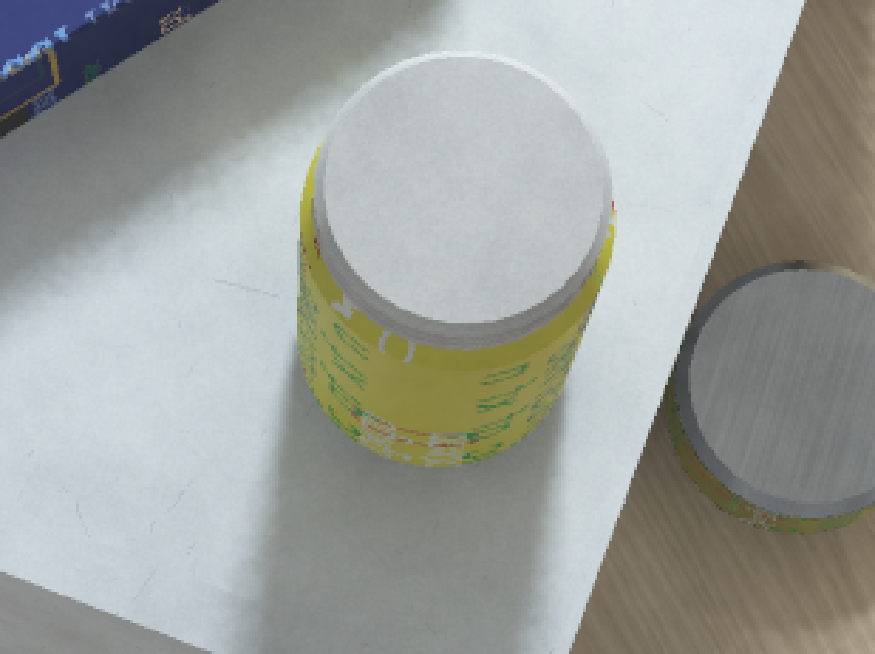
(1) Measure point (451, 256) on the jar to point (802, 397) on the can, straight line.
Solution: 42.1 cm
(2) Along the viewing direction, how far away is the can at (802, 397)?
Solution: 98.7 cm
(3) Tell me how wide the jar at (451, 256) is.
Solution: 6.1 cm
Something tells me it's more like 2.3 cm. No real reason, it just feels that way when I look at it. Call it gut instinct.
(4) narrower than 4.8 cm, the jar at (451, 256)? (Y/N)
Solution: N
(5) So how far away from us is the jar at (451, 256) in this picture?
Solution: 58.8 cm
